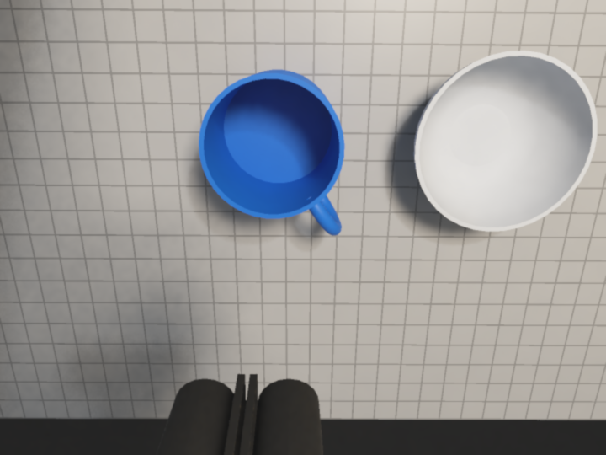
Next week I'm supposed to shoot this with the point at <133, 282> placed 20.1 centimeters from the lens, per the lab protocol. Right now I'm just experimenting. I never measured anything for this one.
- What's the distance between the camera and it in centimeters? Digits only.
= 40.7
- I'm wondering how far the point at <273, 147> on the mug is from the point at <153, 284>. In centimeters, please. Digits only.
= 16.4
